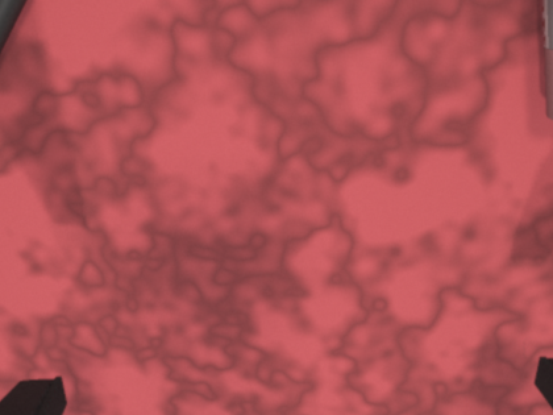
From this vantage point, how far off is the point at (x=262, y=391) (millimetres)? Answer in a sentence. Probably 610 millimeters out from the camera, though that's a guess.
Along the camera's viewing axis, the point at (x=262, y=391) is 157 millimeters out.
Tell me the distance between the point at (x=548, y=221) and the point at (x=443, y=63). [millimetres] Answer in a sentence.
The straight-line distance between the point at (x=548, y=221) and the point at (x=443, y=63) is 46 millimeters.
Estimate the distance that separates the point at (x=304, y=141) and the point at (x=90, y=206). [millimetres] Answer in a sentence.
A straight line from the point at (x=304, y=141) to the point at (x=90, y=206) would be 55 millimeters long.
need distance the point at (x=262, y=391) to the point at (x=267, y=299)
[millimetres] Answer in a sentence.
From the point at (x=262, y=391) to the point at (x=267, y=299) it is 31 millimeters.
